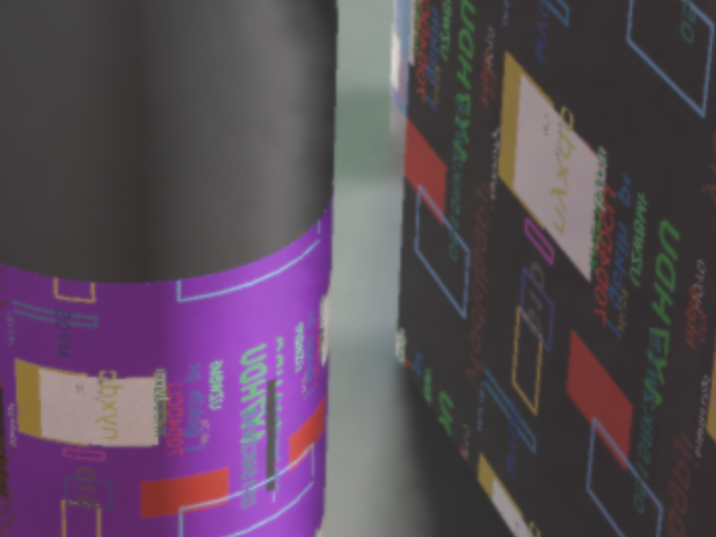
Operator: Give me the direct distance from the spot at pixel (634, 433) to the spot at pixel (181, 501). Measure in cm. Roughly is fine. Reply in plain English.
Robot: 12cm
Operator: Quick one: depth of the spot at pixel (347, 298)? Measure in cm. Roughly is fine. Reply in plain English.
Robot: Around 73cm.
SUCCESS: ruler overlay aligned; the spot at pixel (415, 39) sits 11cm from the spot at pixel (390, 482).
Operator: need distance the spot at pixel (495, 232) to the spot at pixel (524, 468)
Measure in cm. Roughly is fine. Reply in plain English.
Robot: 6cm
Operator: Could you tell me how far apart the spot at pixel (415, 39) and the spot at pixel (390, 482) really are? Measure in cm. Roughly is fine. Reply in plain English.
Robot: The stated value is 11cm.
